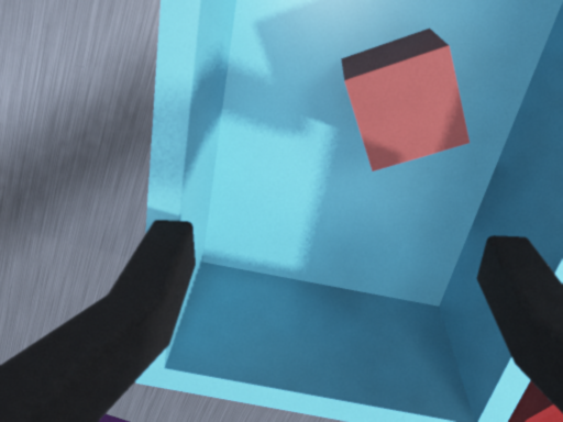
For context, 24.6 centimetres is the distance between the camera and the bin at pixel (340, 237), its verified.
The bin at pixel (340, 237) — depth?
24.6 centimetres
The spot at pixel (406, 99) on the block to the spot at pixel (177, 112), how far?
7.8 centimetres
